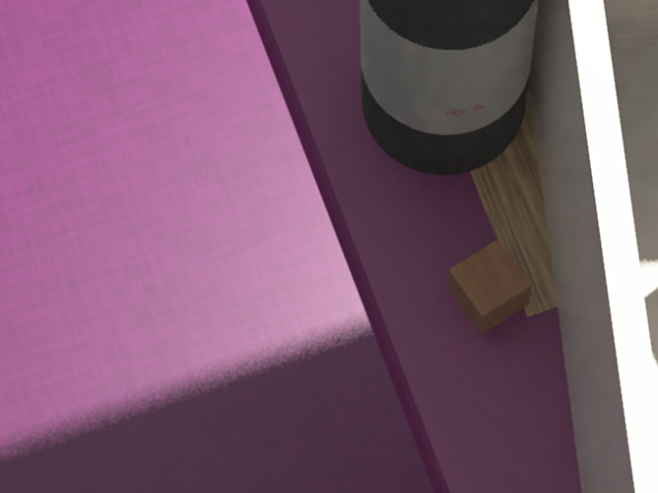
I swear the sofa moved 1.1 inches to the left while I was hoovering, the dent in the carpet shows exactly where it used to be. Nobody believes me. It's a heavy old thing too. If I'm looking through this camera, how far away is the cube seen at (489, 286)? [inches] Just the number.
45.3
